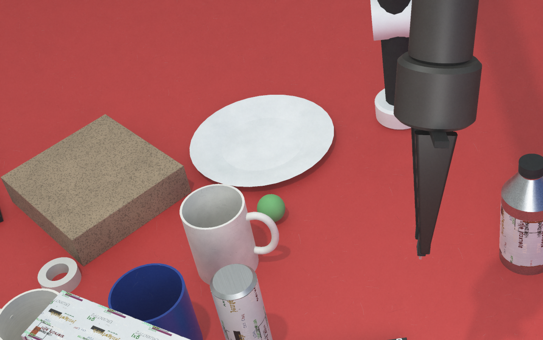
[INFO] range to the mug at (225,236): 101.1 centimeters.
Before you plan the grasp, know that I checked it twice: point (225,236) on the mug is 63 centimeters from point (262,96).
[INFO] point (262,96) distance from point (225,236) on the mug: 63 centimeters.
